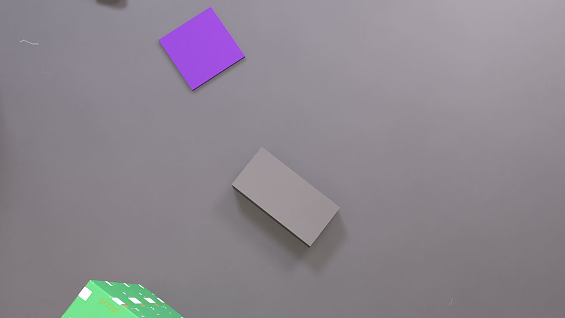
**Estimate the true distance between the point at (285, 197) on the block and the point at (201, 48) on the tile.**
13.5 cm

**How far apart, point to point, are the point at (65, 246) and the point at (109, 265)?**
Straight line: 3.6 cm.

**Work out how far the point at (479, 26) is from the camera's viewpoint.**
60.9 cm, roughly.

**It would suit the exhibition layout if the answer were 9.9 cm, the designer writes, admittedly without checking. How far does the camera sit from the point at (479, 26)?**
The point at (479, 26) sits about 60.9 cm away.

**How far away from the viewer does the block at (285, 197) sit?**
56.5 cm from the camera.

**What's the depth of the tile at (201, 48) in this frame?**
60.3 cm or so.

